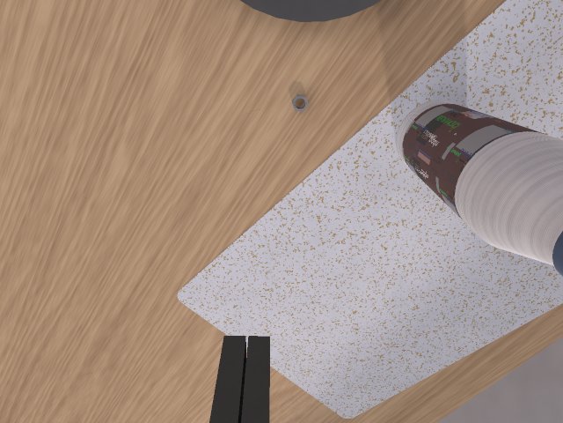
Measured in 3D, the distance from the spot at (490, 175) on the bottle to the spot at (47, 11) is 0.255 meters.
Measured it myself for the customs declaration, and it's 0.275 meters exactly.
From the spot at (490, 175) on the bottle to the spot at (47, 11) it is 0.275 meters.
